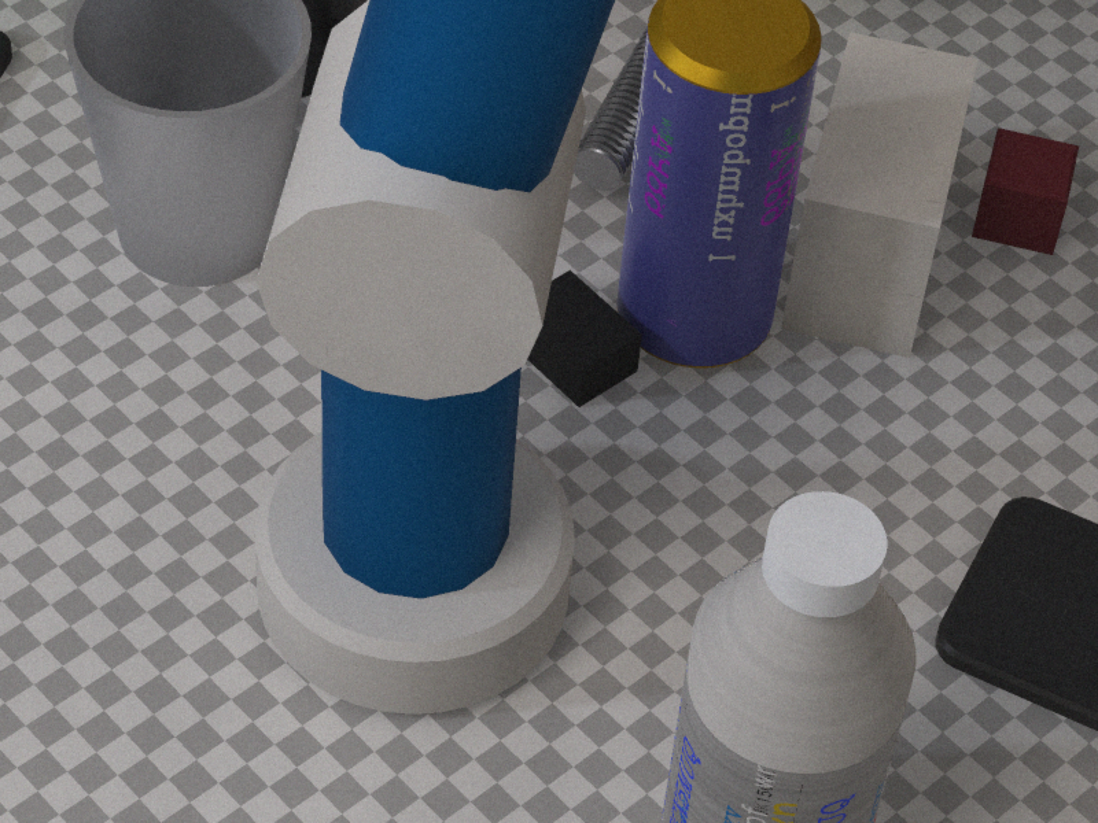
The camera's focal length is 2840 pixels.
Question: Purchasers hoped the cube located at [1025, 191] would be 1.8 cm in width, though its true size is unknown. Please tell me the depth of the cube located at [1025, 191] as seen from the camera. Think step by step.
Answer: Real size ≈ 2.9 cm
Endpoints: (984, 182), (1067, 200)
Apparent size = sqrt((1067 - 984)^2 + (200 - 182)^2) = 85 px
Depth = focal length * real size / apparent size = 2840 * 2.9 / 85 = 96.9 cm
